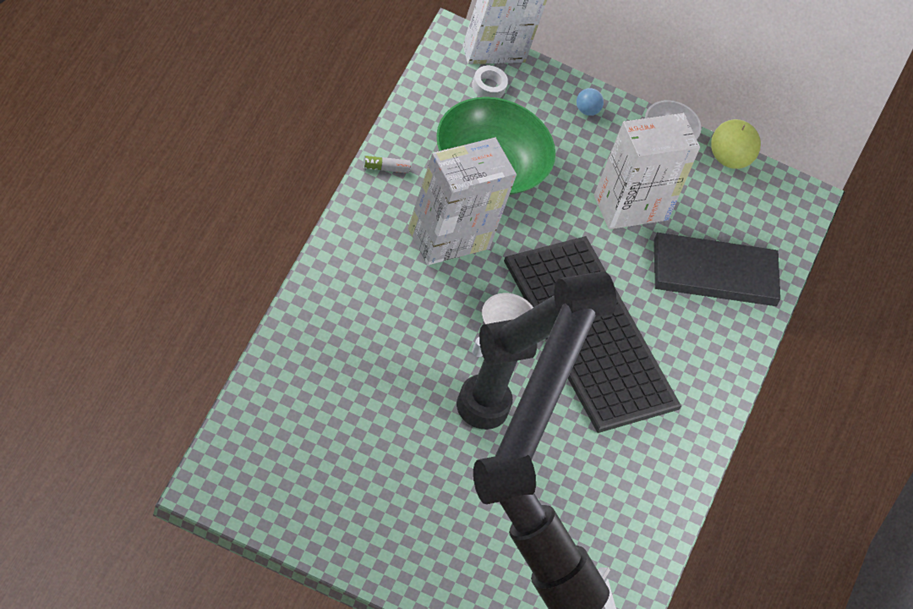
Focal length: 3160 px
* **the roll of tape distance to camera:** 4.61 metres
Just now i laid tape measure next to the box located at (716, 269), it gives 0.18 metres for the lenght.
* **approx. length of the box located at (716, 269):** 0.18 metres
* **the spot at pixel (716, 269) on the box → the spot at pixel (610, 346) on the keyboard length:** 0.22 metres
